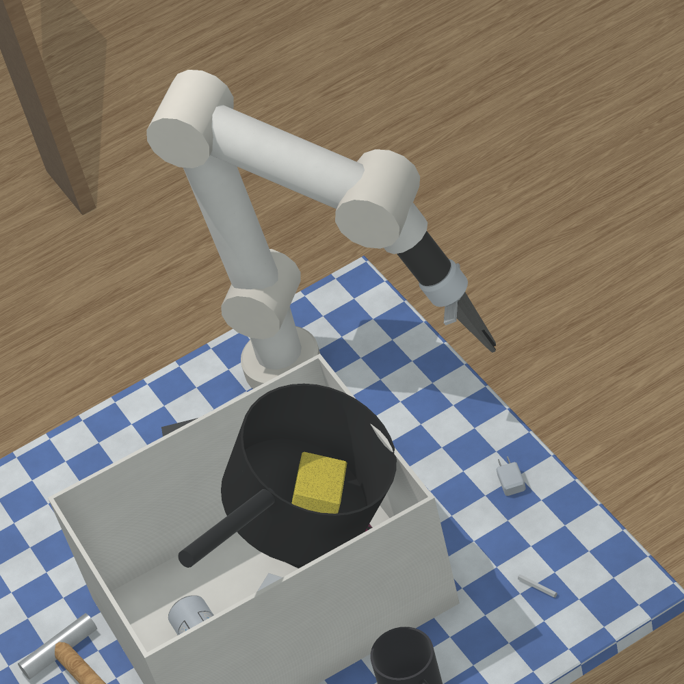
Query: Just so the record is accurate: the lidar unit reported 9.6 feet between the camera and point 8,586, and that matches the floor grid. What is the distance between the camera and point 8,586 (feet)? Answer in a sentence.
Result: Seen from the camera, point 8,586 lies at a depth of 9.6 feet.
